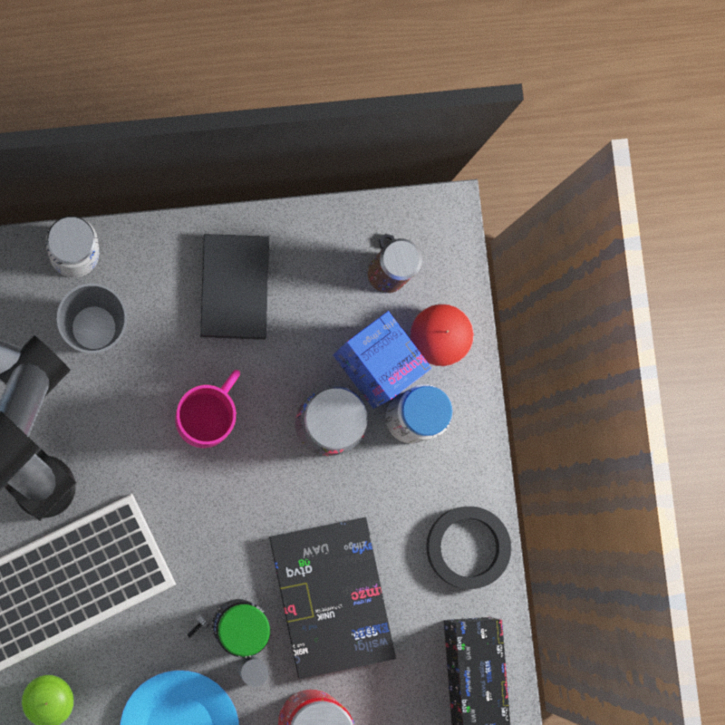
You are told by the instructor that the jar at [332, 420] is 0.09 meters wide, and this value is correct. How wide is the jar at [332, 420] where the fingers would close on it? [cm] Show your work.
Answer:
Real size = 9.0 cm (from the question)
So the width is 9.0 cm.
